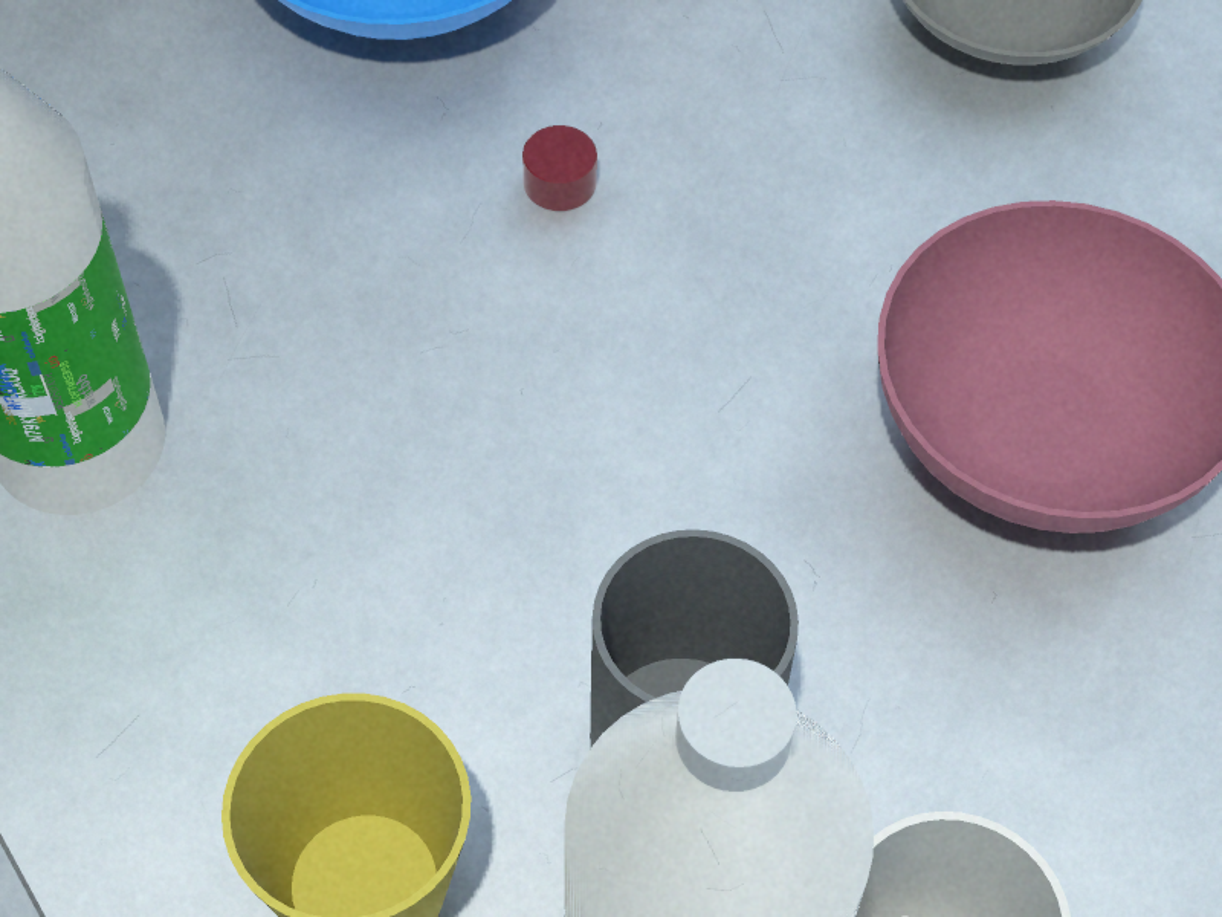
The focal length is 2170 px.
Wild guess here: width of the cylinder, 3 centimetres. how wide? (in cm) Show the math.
Distance from the camera ≈ 100.7 cm
Endpoints: (523, 168), (596, 168)
Apparent size = 596 - 523 = 73 px
Actual size = distance from the camera * apparent size / focal length = 100.7 * 73 / 2170 = 3.4 cm
